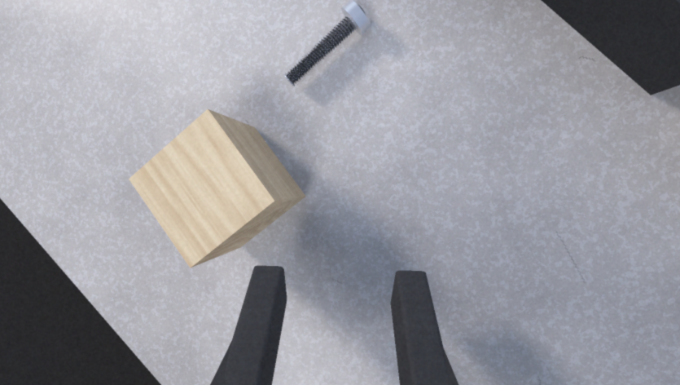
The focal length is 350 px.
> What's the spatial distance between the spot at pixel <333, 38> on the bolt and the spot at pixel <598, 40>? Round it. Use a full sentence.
The direct distance between the spot at pixel <333, 38> on the bolt and the spot at pixel <598, 40> works out to 0.09 metres.
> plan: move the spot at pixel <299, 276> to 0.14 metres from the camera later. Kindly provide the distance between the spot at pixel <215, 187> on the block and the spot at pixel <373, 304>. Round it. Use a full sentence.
Going straight from the spot at pixel <215, 187> on the block to the spot at pixel <373, 304> covers 0.07 metres.
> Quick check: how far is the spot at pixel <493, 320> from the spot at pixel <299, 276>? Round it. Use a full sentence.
Measured in 3D, the distance from the spot at pixel <493, 320> to the spot at pixel <299, 276> is 0.07 metres.
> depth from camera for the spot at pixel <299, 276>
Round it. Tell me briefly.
The depth of the spot at pixel <299, 276> is 0.13 metres.
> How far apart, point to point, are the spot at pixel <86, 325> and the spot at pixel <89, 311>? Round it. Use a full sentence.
Between the spot at pixel <86, 325> and the spot at pixel <89, 311>, the distance is 0.02 metres.
